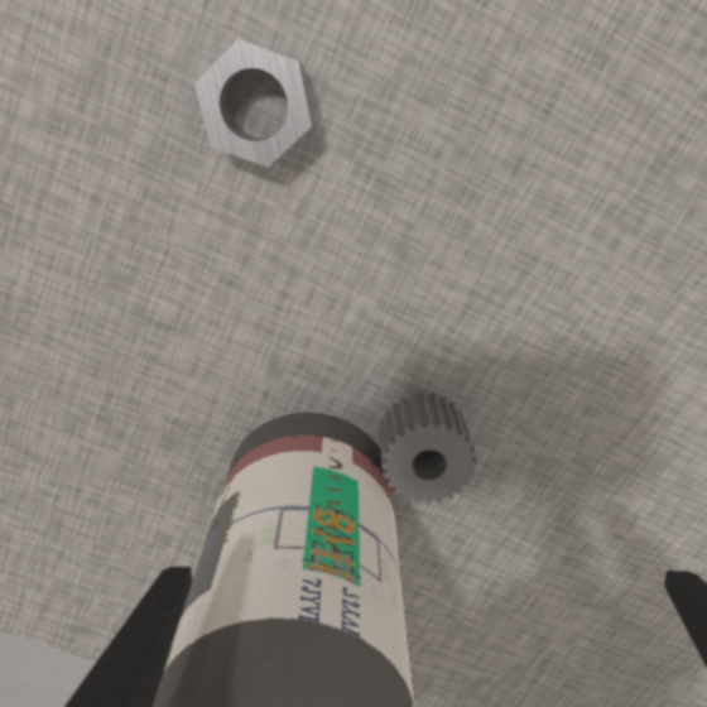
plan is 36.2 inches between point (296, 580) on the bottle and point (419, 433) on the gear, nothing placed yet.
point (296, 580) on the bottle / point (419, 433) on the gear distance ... 2.5 inches.
